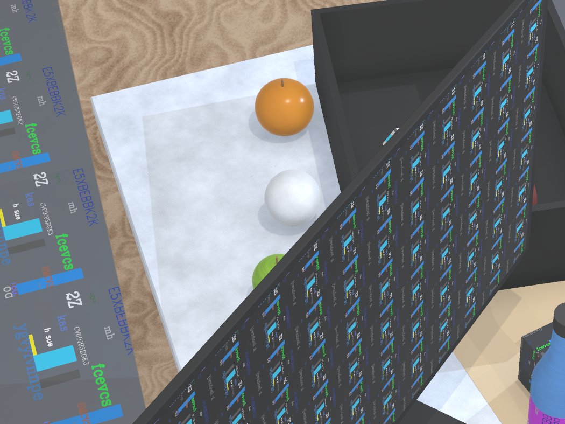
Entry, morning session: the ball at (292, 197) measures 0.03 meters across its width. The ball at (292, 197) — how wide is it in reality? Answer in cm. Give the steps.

Physical size ≈ 3.0 cm (given)
Answer: 3.0 cm
